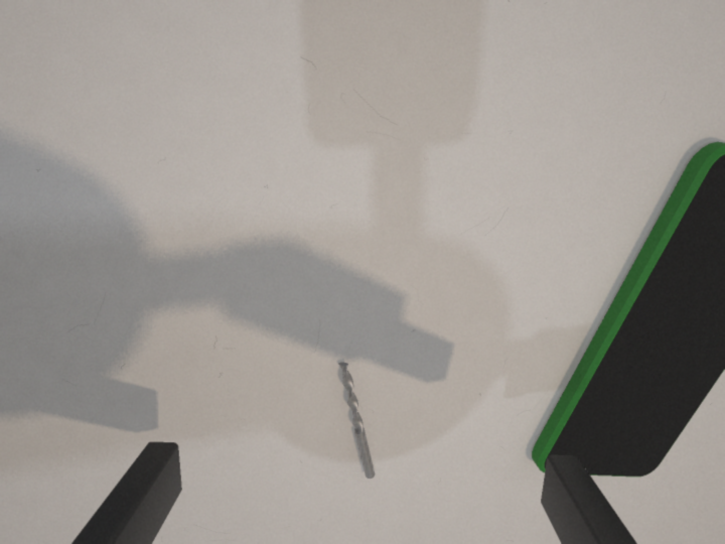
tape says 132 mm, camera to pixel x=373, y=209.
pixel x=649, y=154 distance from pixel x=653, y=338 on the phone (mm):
69
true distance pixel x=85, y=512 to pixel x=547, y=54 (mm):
202
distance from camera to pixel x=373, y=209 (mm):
132
